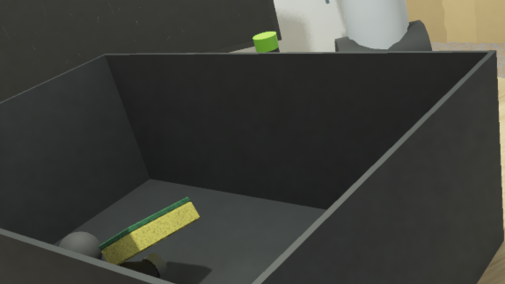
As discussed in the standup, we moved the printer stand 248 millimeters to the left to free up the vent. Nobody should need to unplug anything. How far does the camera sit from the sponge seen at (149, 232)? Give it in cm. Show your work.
Real size ≈ 11.4 cm
Edges: (105, 256), (193, 206)
Apparent size = sqrt((193 - 105)^2 + (256 - 206)^2) = 101 px
Focal length ≈ 610 px
Depth = focal length * real size / apparent size = 610 * 11.4 / 101 = 68.9 cm
